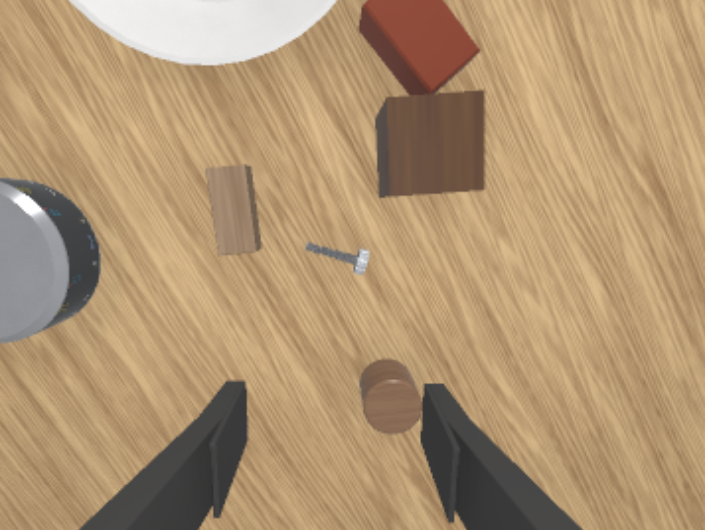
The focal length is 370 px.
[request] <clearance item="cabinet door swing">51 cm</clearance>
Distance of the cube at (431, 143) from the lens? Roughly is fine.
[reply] Roughly 17 cm from the viewpoint.
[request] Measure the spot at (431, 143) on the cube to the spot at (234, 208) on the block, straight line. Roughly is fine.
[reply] 10 cm
